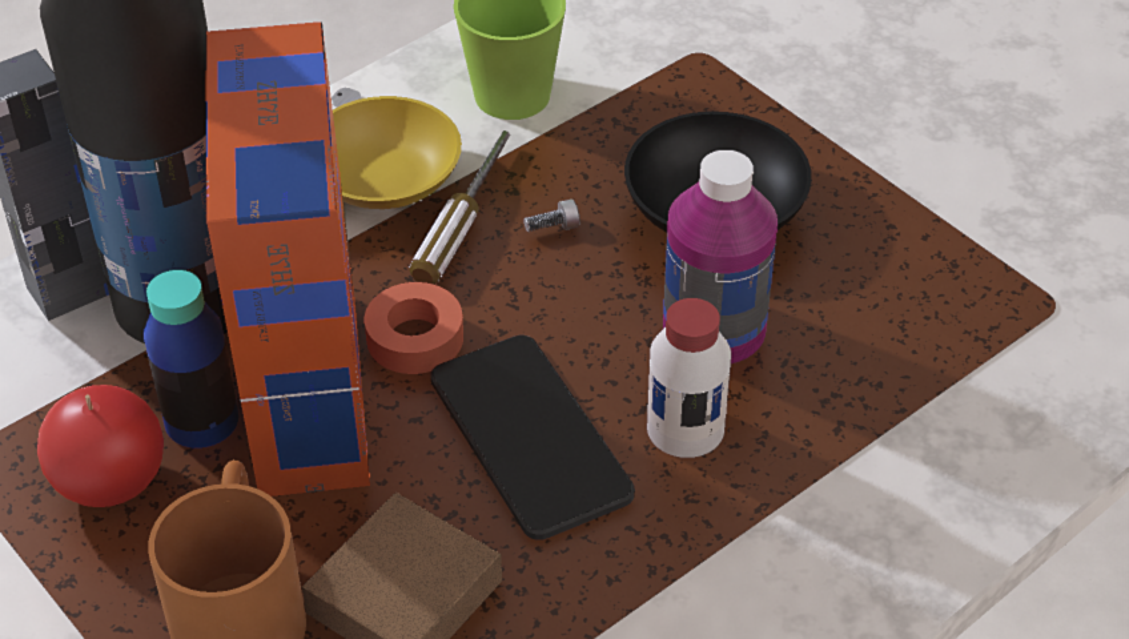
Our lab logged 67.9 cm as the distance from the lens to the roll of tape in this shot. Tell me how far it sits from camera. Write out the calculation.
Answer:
Distance ≈ 67.9 cm (from the question)
Answer: 67.9 cm
